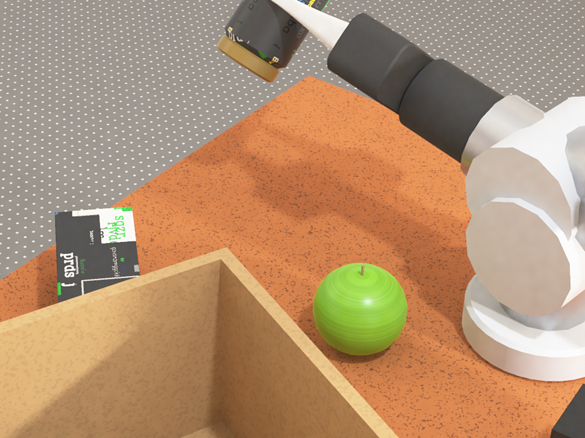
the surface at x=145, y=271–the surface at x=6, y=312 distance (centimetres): 13.5
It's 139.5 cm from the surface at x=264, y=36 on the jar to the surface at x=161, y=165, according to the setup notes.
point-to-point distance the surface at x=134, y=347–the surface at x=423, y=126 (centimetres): 31.6
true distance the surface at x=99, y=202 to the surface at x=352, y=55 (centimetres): 142.6
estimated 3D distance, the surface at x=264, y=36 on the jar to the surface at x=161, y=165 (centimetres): 139.5
